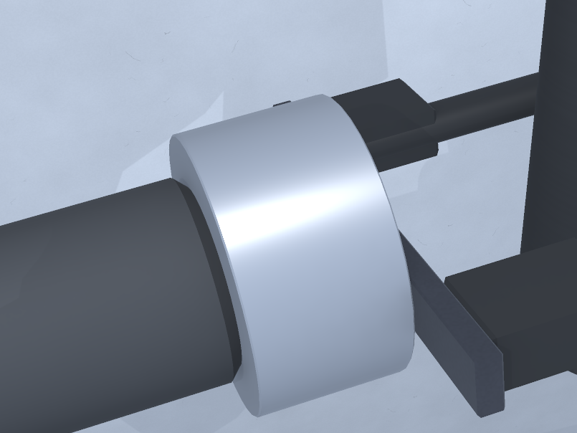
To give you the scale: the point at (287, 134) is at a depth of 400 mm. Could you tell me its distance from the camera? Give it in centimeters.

The stated value is 40 centimetres.

